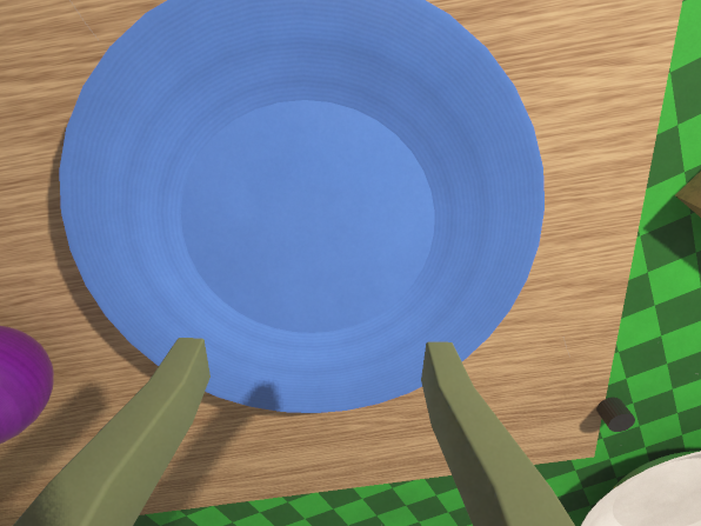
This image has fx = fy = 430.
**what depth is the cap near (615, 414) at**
29.7 centimetres

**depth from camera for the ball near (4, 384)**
21.6 centimetres

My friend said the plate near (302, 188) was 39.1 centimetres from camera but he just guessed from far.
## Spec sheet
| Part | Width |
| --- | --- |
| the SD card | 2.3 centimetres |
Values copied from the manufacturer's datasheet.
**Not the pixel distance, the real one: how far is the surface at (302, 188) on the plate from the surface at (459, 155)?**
7.8 centimetres

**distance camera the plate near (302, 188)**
21.9 centimetres

